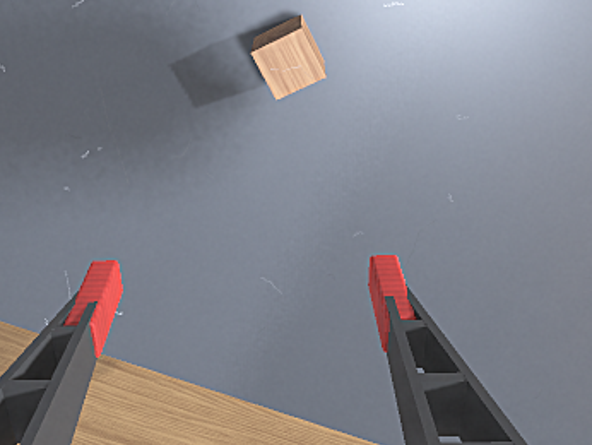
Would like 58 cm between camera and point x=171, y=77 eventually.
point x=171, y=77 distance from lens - 28.5 cm
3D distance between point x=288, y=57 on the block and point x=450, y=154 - 10.2 cm
